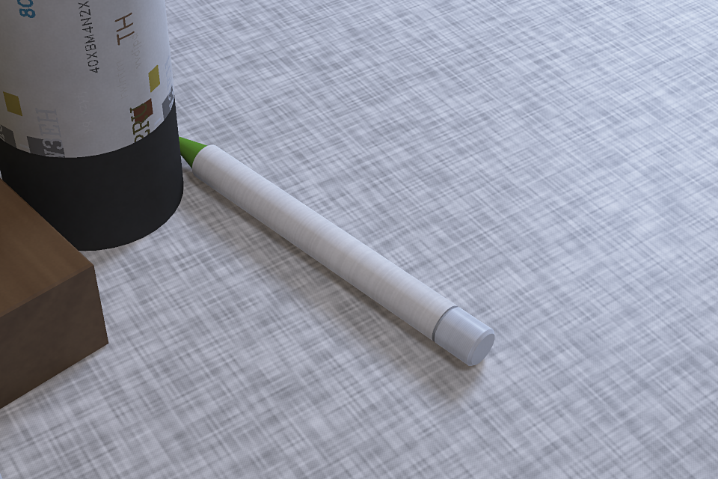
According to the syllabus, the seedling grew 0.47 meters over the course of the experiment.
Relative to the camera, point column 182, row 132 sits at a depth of 0.415 meters.
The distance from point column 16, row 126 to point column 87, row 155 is 0.022 meters.
